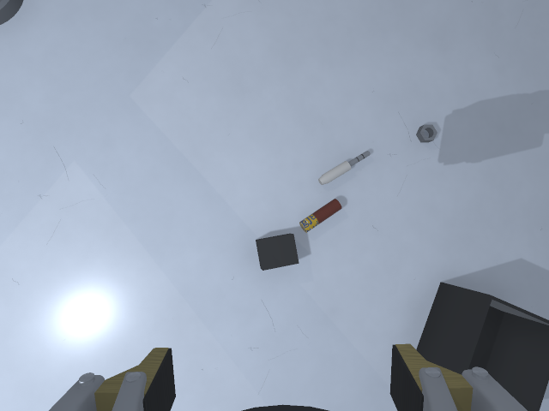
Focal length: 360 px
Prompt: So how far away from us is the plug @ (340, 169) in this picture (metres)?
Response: That's 0.409 m.

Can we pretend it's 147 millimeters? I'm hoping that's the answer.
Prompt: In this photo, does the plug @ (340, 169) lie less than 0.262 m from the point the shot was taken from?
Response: nope

